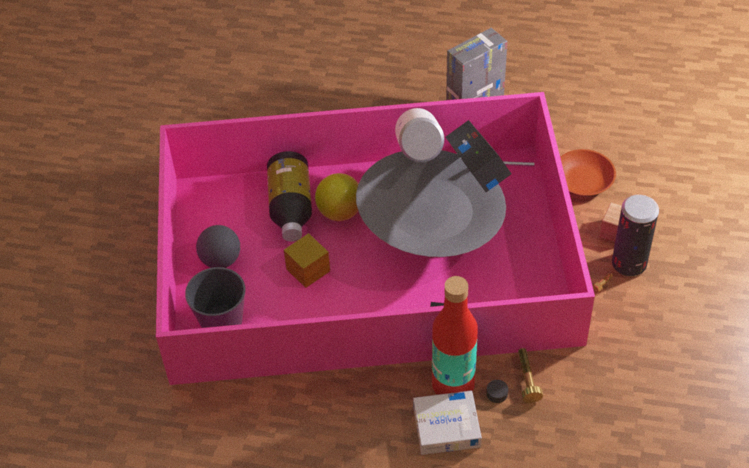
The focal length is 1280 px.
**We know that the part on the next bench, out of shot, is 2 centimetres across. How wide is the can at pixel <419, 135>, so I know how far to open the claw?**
I'd put it at 6 centimetres.

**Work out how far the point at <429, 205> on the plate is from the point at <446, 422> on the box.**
Approximately 35 centimetres.

